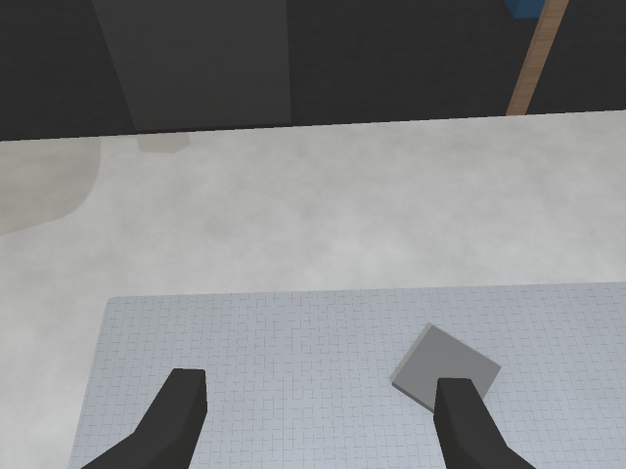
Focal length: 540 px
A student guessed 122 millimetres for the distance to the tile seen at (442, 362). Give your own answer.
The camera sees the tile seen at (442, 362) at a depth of 475 millimetres.
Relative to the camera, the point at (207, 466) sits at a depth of 429 millimetres.
